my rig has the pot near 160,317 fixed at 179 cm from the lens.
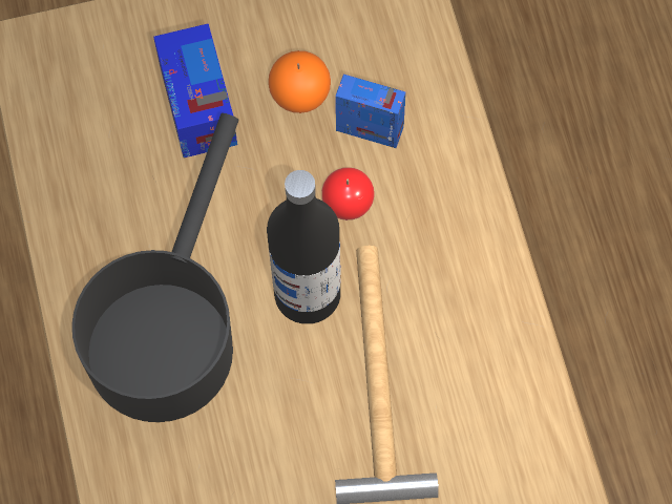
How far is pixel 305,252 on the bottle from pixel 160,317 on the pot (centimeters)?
Approx. 23 cm
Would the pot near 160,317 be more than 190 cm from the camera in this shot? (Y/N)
N
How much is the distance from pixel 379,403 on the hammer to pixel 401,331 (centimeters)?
Approx. 9 cm
